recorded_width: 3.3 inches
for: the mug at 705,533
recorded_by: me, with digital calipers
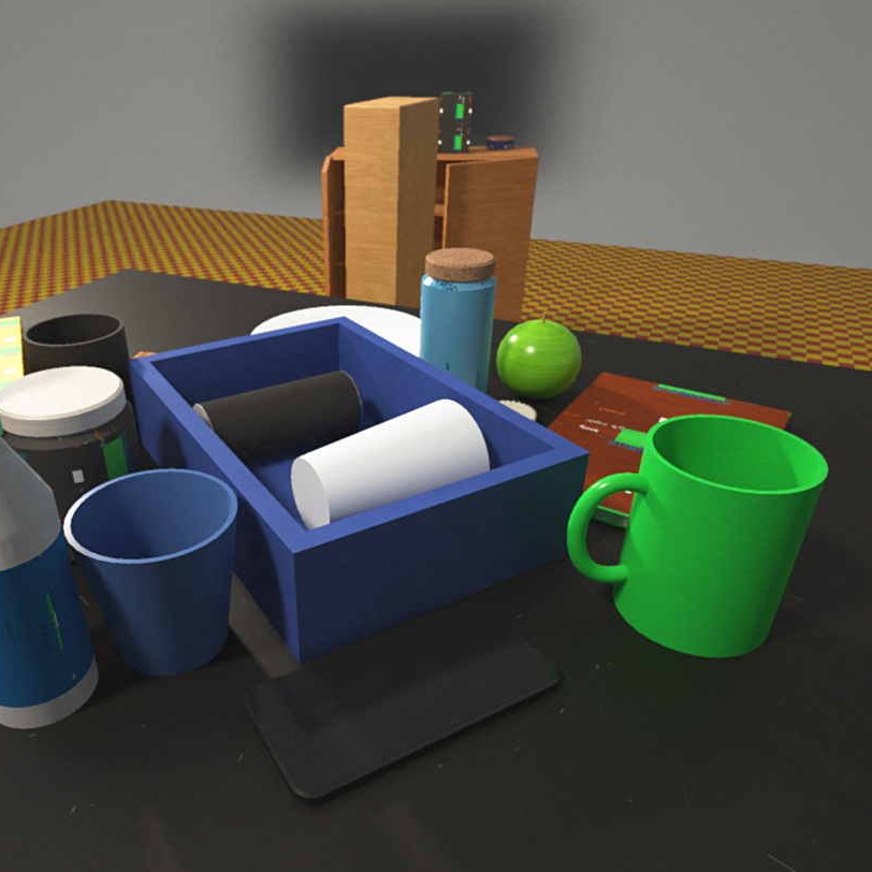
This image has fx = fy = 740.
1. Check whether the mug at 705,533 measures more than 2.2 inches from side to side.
Yes
